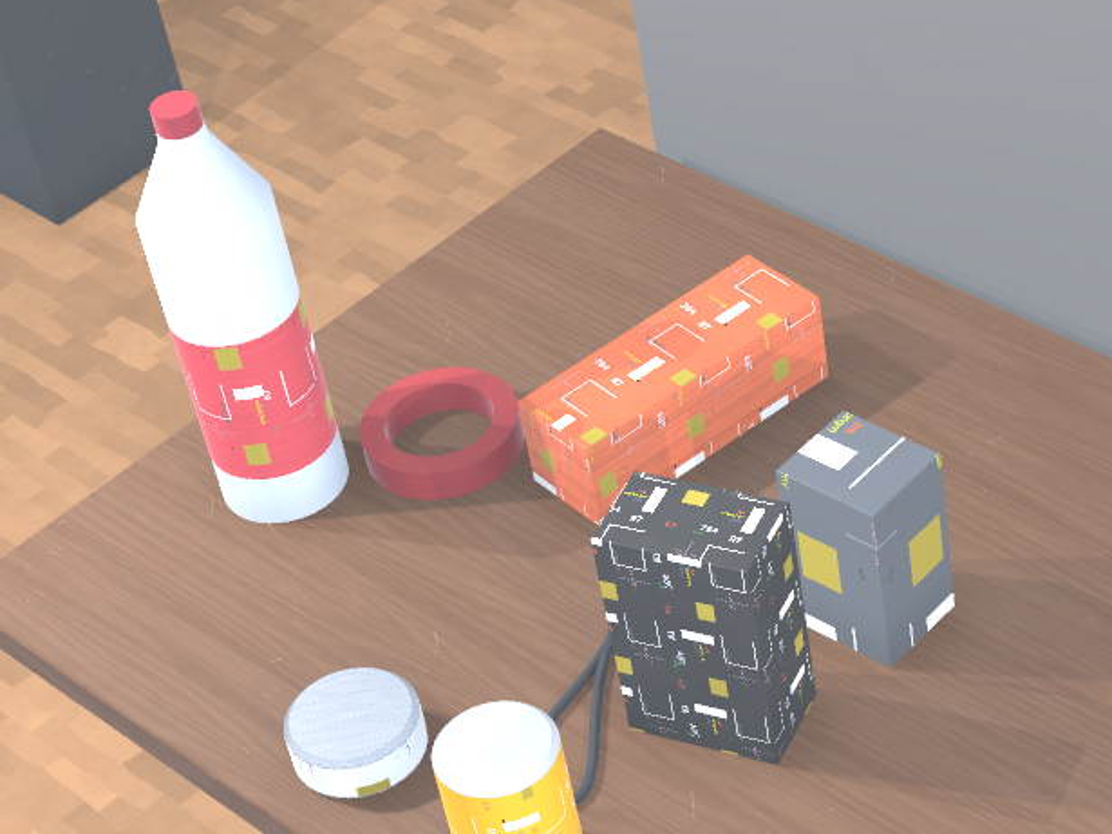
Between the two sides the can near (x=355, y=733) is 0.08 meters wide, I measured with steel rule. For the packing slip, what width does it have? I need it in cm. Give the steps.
Real size ≈ 8.0 cm, as given
There's nothing to calculate: the width is 8.0 cm.
